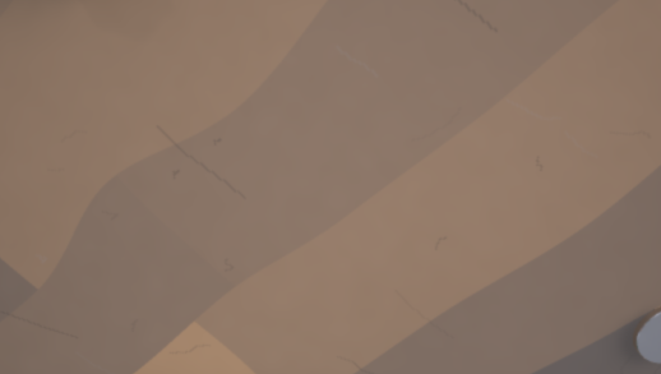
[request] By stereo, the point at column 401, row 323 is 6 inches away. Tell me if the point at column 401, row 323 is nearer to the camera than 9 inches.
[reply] Yes
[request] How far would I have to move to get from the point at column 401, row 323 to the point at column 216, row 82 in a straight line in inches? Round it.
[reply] 4
